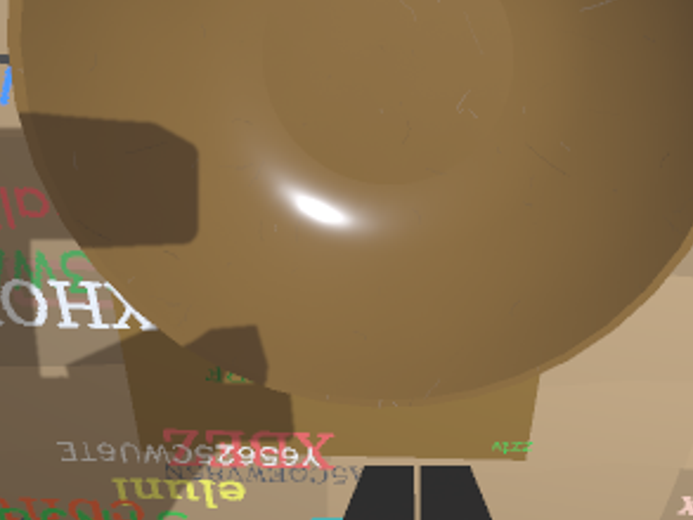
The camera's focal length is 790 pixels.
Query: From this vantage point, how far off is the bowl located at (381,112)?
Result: approximately 25.3 cm
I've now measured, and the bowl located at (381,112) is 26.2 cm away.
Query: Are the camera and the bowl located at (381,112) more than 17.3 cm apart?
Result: yes
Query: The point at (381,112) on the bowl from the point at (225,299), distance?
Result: approximately 7.9 cm
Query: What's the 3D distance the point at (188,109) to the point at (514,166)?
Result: approximately 10.6 cm
